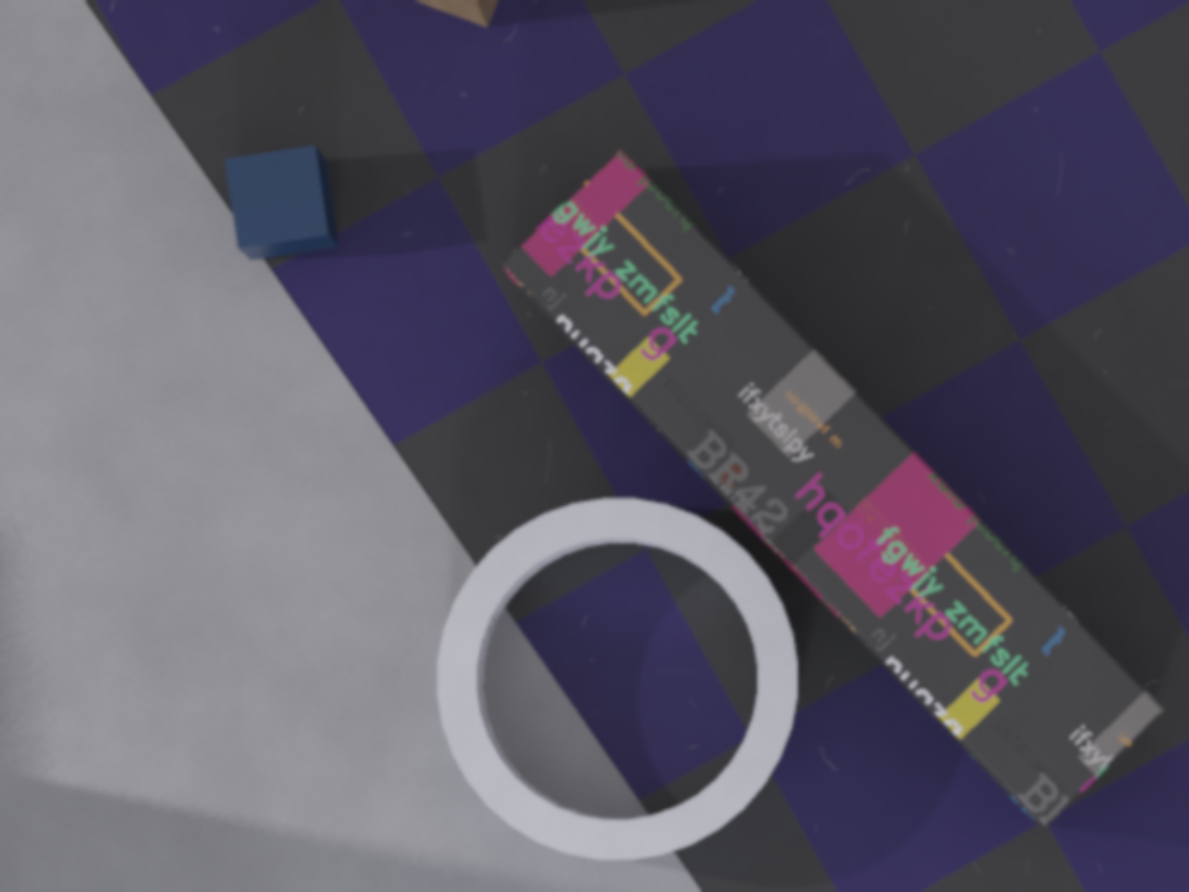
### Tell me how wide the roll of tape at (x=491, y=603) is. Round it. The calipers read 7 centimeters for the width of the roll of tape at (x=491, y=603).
7 centimeters

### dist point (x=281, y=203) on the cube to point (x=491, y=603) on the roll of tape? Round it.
about 9 centimeters

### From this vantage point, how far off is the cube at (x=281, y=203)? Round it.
about 73 centimeters

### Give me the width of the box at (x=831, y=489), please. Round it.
about 3 centimeters

